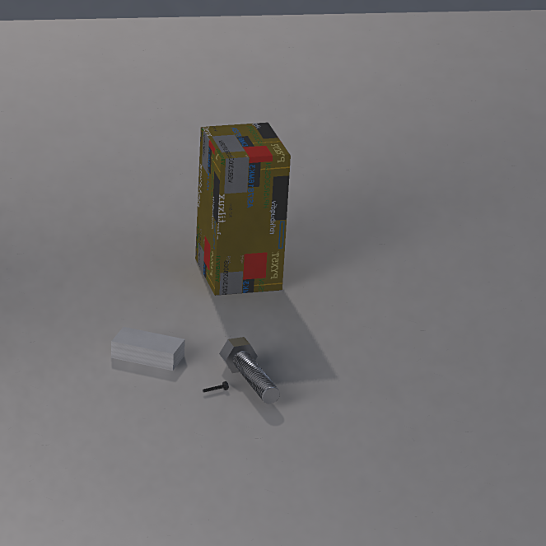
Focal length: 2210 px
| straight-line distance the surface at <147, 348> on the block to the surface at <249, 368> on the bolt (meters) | 0.09 |
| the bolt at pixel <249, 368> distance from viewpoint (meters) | 1.78 |
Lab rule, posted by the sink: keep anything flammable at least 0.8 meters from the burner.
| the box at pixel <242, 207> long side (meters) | 0.15 |
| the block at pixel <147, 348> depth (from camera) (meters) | 1.82 |
